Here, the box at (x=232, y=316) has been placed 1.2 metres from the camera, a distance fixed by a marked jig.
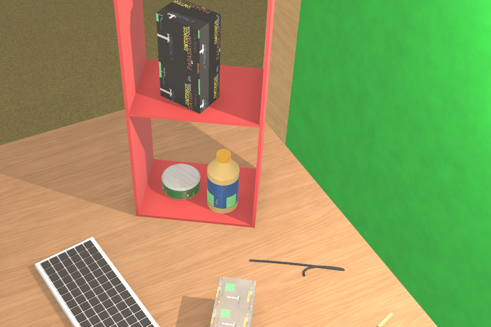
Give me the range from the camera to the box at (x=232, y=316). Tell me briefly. Depth: 1.2 metres.
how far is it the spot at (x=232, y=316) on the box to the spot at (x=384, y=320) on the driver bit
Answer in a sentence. I get 0.29 metres.
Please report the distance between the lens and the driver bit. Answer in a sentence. That's 1.28 metres.
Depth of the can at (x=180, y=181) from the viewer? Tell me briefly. 1.47 metres from the camera.
